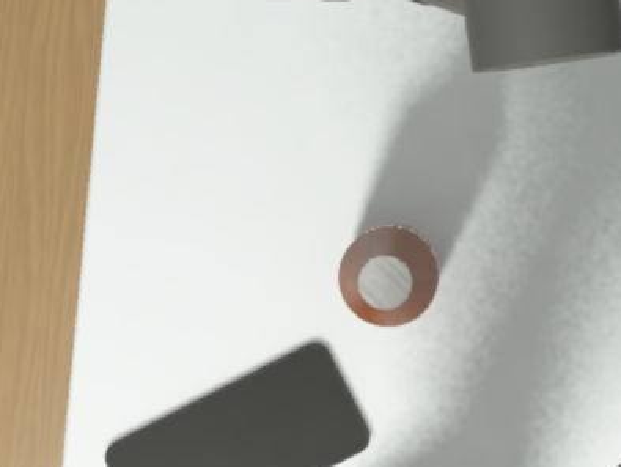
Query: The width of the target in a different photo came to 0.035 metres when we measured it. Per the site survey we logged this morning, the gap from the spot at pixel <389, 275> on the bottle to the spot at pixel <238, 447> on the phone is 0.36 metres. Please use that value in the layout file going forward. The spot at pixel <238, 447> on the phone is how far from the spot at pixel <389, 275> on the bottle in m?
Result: 0.36 metres
